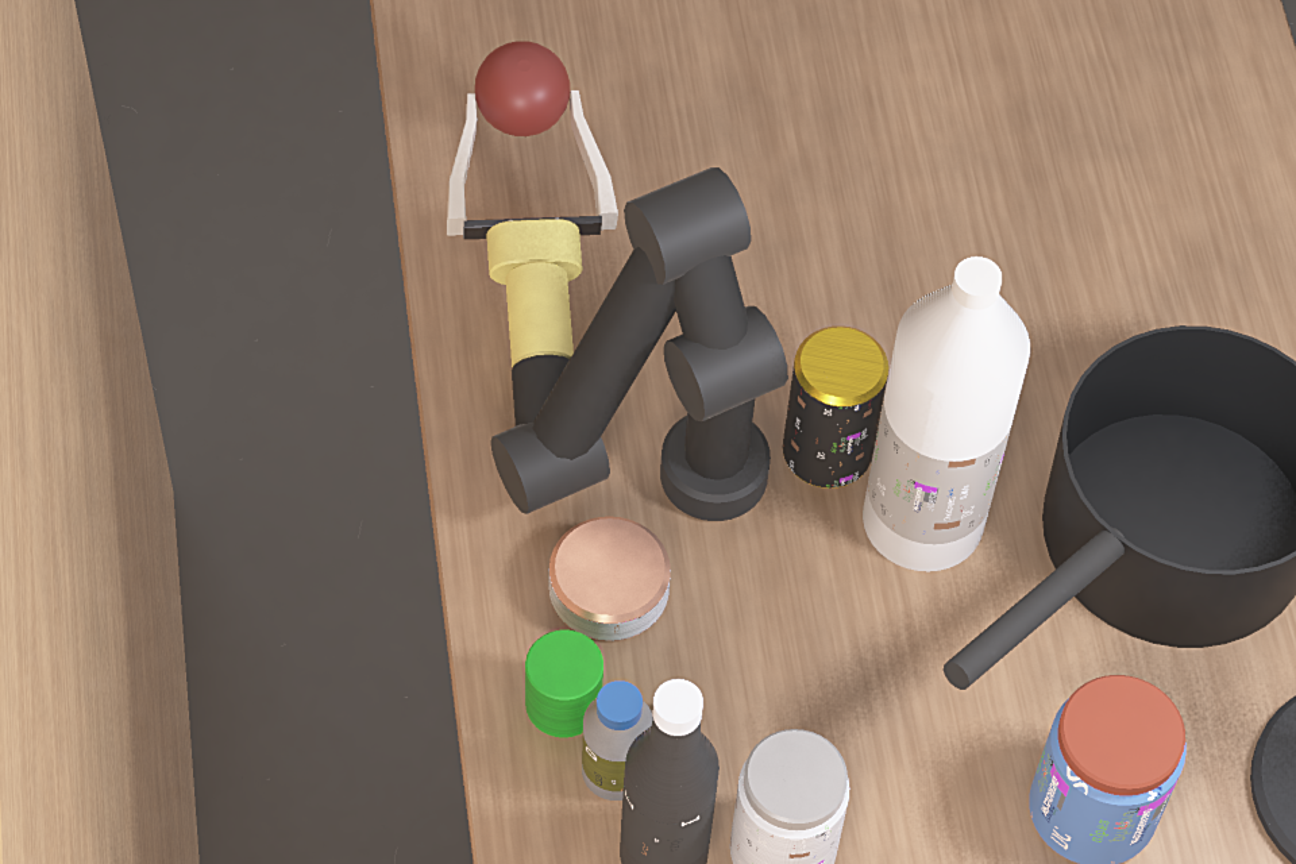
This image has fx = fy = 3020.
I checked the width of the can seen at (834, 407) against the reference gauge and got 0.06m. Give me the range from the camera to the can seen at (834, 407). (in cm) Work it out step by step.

Actual size ≈ 6.0 cm, as given
Opposite edges: (788, 400), (879, 413)
Size in pixels = √((879 - 788)² + (413 - 400)²) = 92 px
Distance from the camera = focal length × actual size / size in pixels = 3020 × 6.0 / 92 = 197.0 cm
